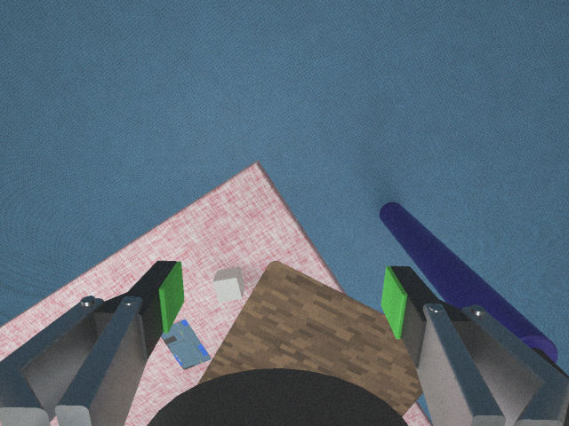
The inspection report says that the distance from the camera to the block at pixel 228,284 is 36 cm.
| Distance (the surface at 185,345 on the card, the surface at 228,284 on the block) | 12 cm |
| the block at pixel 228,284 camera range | 36 cm |
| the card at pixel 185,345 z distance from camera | 42 cm |
